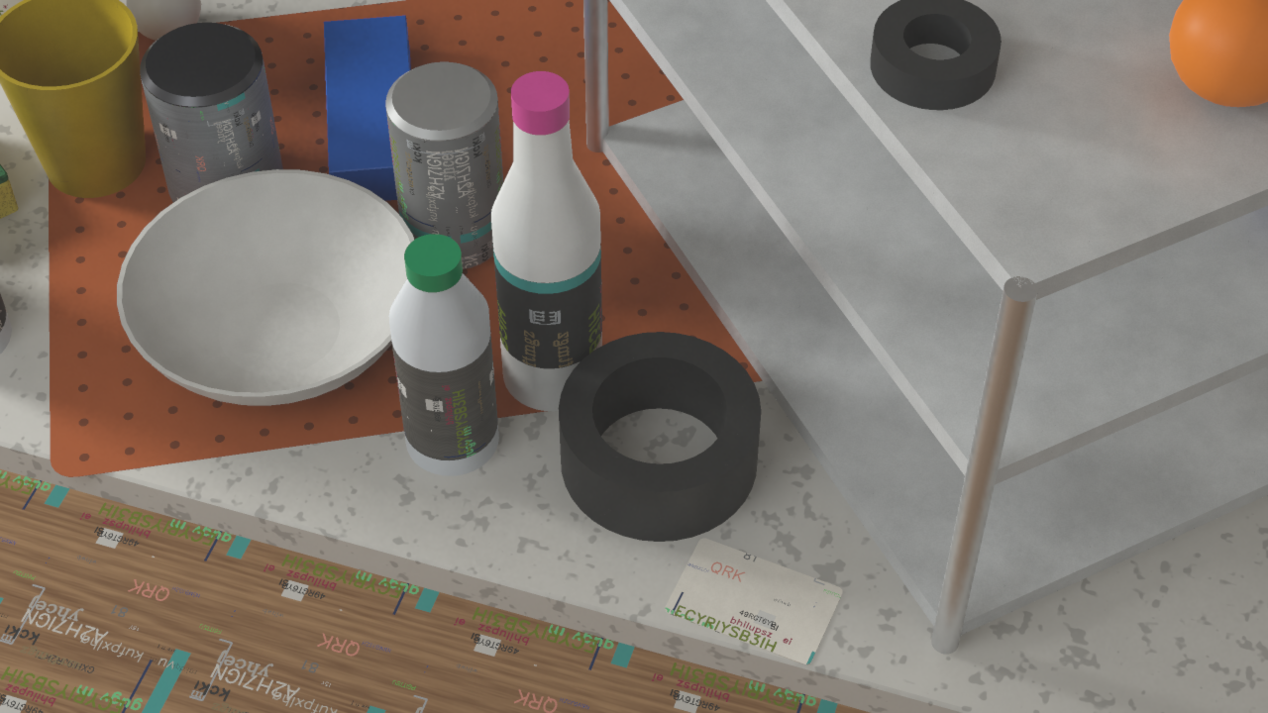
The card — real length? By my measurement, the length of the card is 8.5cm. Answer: 8.5cm.
